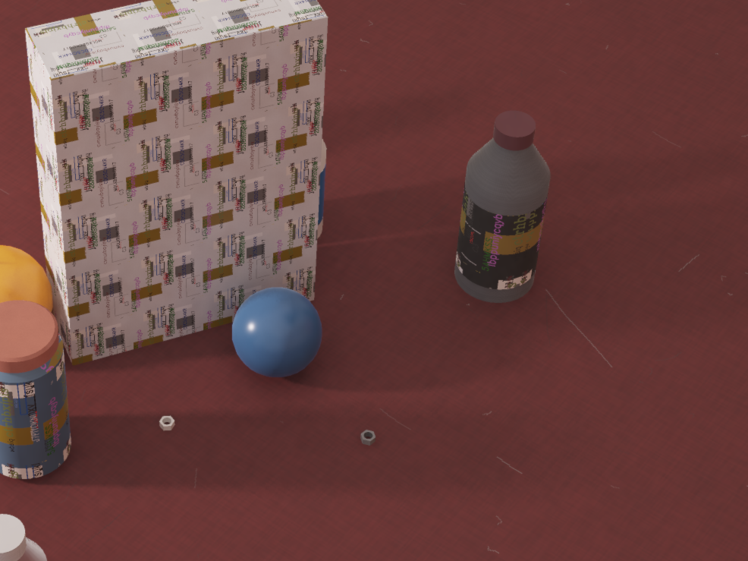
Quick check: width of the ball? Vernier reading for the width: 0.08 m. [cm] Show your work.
True span = 8.0 cm (given)
There's nothing to calculate: the width is 8.0 cm.
